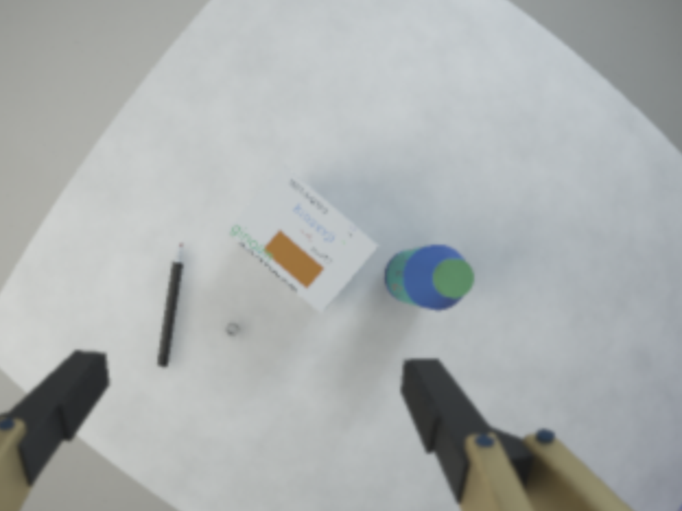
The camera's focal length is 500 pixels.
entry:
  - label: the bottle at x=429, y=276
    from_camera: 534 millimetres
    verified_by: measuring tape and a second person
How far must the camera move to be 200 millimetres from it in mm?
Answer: 334 millimetres
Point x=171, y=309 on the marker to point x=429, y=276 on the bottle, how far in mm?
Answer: about 358 millimetres
